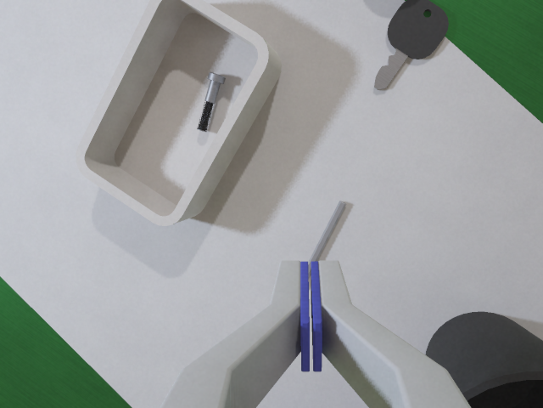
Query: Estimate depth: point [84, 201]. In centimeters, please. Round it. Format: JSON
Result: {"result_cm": 28}
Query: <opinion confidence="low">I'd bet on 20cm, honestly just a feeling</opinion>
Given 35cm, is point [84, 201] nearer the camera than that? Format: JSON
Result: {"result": true}
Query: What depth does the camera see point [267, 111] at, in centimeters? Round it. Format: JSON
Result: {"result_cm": 25}
